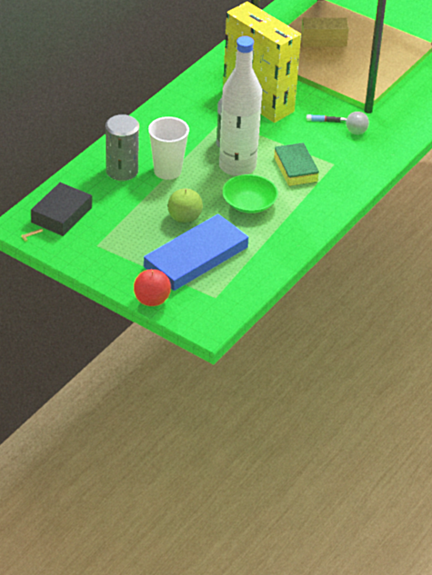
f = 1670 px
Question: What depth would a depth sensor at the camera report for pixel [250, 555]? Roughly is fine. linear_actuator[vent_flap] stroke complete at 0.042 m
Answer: 3.8 m

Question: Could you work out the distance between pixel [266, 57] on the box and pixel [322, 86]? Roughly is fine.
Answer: 0.2 m

